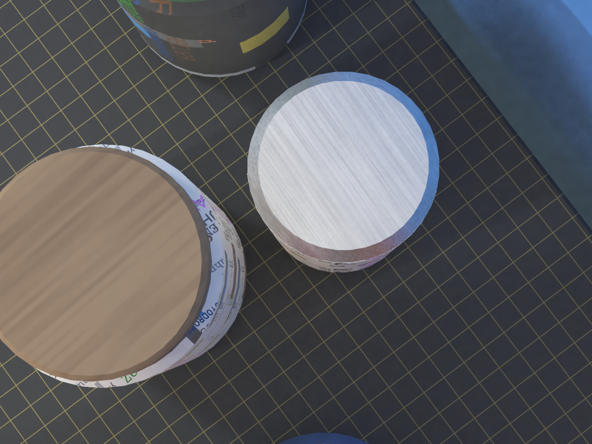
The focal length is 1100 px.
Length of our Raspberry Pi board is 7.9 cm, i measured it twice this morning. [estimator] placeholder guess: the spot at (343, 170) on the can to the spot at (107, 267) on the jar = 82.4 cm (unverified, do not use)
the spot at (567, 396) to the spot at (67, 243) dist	24.2 cm
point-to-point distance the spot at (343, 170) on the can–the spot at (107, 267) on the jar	8.5 cm
